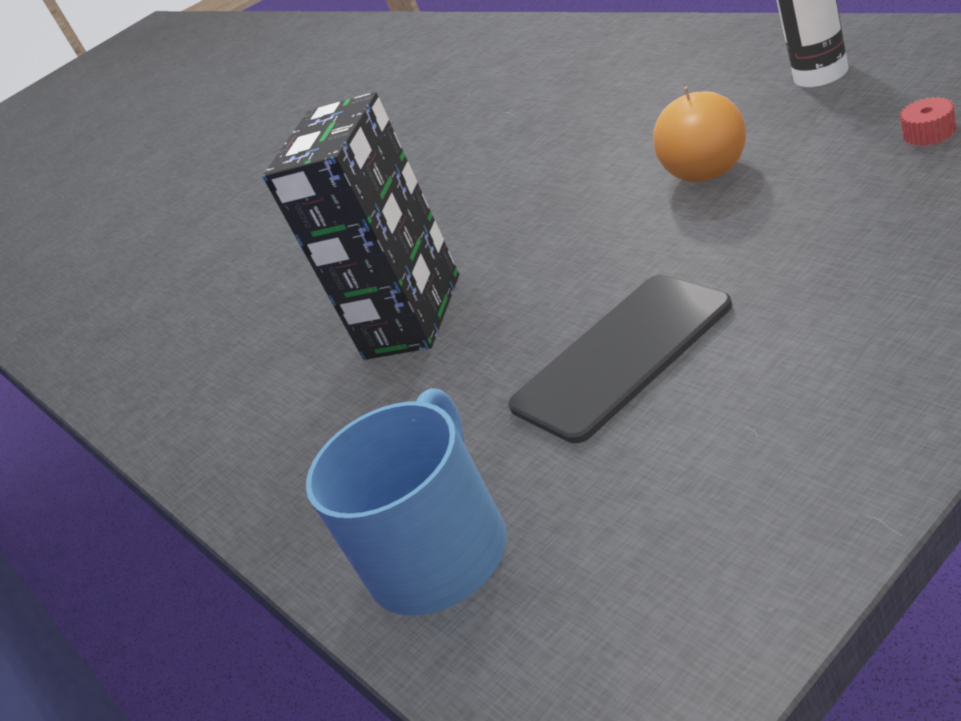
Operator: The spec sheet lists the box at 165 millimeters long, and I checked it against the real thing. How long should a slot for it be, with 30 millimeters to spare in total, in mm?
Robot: 195
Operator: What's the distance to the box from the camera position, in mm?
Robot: 620
